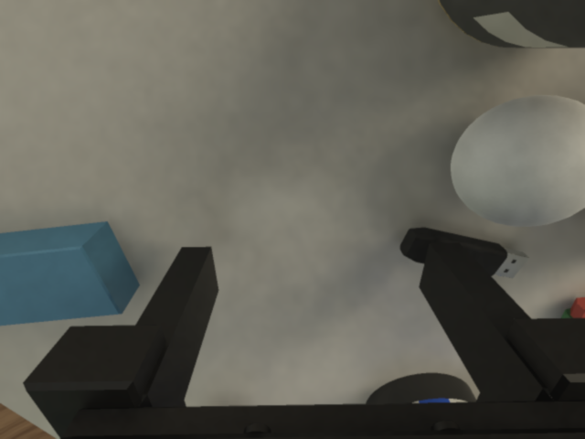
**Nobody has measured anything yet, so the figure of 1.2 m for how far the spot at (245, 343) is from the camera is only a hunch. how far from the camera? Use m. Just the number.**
0.159

